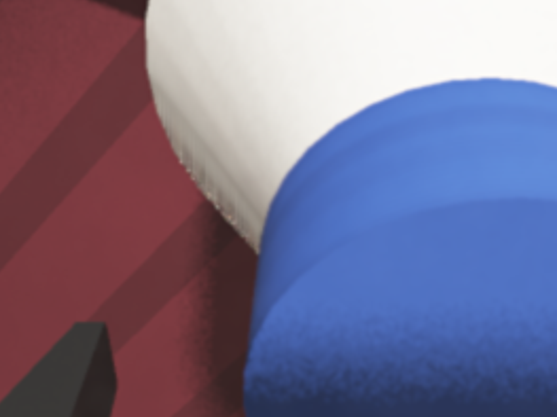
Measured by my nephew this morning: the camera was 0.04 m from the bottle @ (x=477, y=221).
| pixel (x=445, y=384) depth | 0.045 m |
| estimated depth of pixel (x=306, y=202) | 0.046 m |
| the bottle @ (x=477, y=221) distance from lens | 0.04 m |
